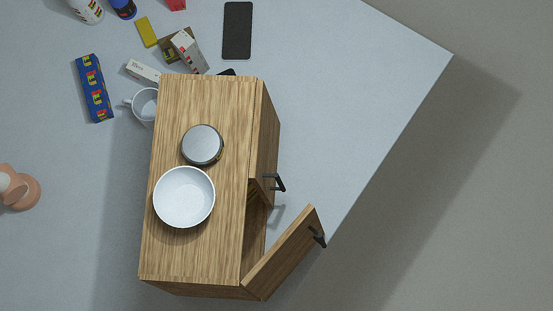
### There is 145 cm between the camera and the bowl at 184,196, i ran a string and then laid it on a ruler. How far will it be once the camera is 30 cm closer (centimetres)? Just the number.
115

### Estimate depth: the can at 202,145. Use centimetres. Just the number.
144

